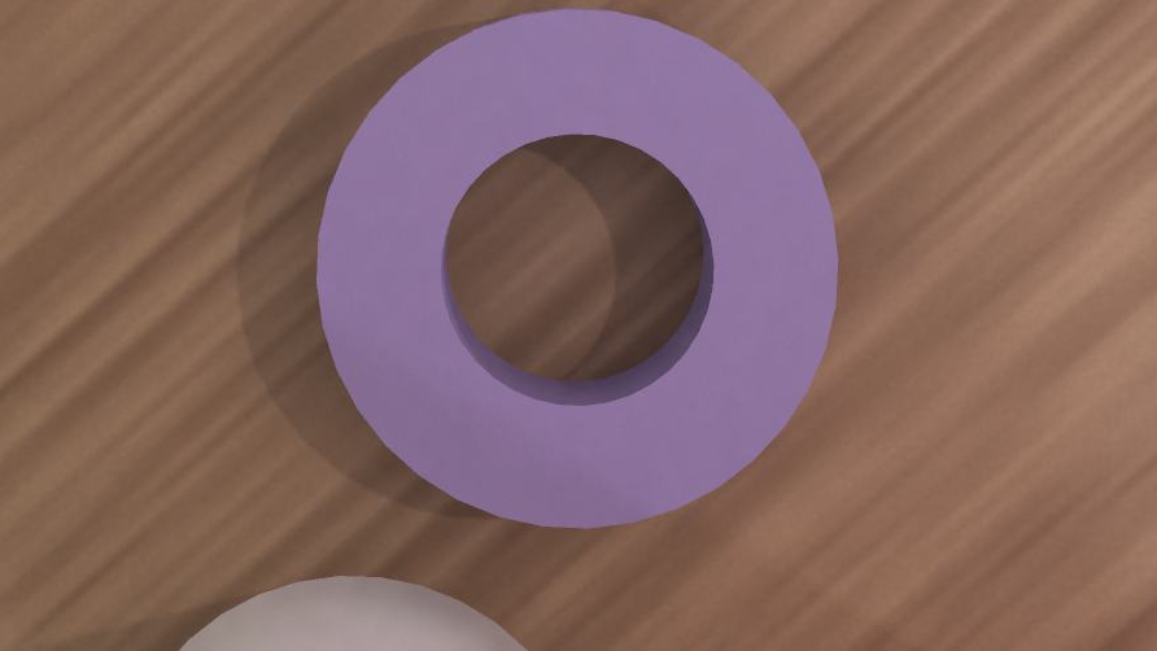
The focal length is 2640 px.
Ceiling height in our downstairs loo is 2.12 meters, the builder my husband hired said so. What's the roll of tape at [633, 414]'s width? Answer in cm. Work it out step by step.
Distance from the camera ≈ 30.9 cm
Edge pixels: (358, 129), (796, 408)
Apparent span = √((796 − 358)² + (408 − 129)²) = 519 px
True span = distance from the camera × apparent span ÷ focal length = 30.9 × 519 ÷ 2640 = 6.1 cm
